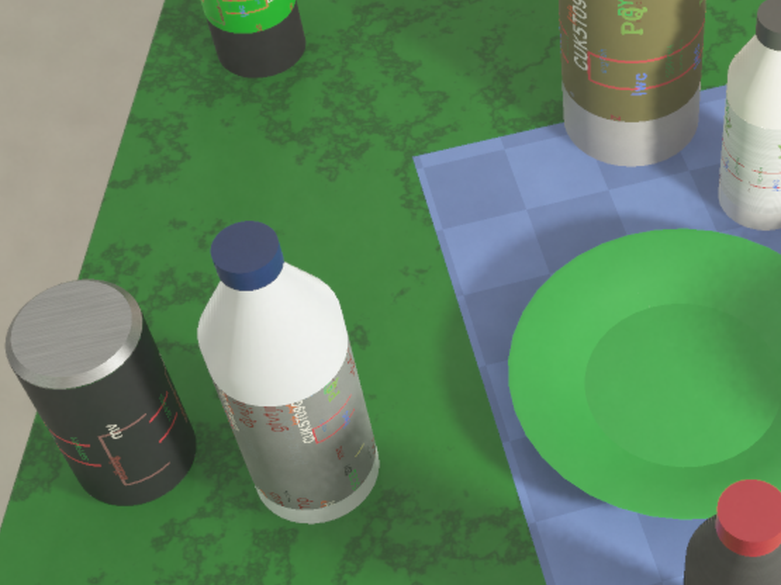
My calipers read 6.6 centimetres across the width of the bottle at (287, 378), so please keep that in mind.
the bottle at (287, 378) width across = 6.6 centimetres
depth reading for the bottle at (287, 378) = 68.6 centimetres
